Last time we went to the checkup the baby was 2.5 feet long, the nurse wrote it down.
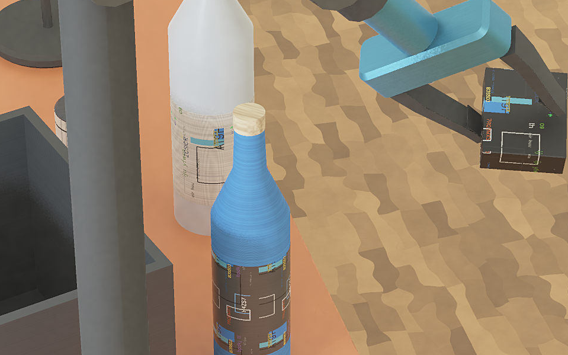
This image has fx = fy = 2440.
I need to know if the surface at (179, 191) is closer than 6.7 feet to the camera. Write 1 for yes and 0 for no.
0
